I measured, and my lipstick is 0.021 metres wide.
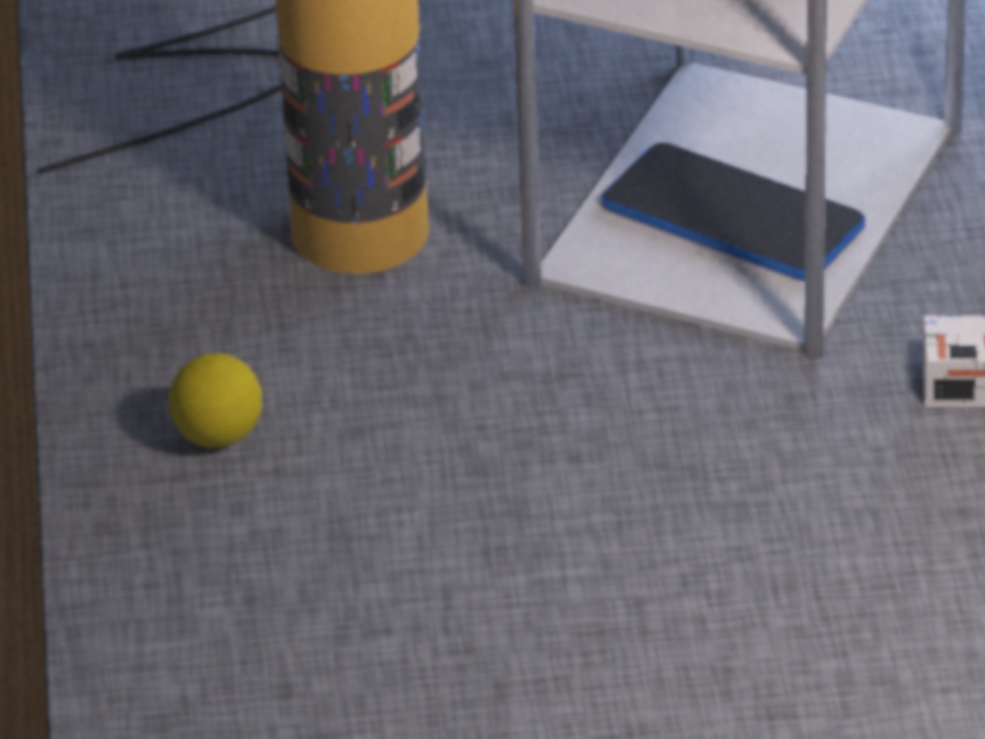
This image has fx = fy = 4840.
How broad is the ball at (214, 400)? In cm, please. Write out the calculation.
Depth ≈ 290.2 cm
Edge pixels: (169, 400), (261, 400)
Apparent size = 261 − 169 = 92 px
Physical size = depth × apparent size / focal length = 290.2 × 92 / 4840 = 5.5 cm
